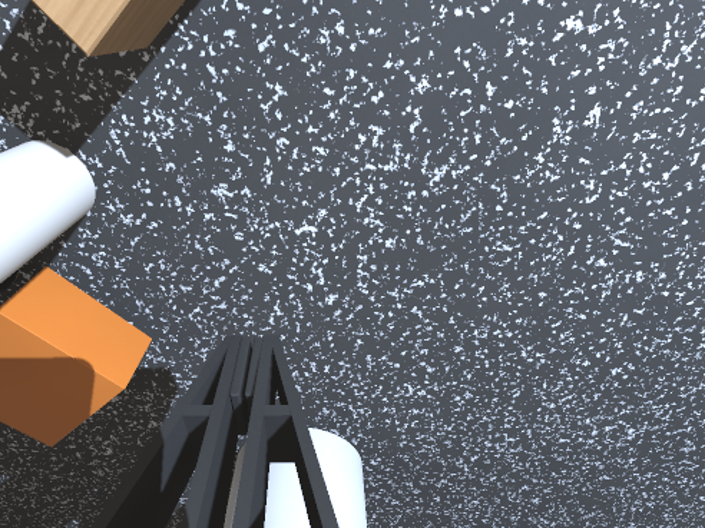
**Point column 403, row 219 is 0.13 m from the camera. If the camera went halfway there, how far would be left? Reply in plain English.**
Going by the figure you gave, it's 0.065 m.

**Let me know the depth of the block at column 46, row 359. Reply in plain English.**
The block at column 46, row 359 has a depth from the camera of 0.119 m.

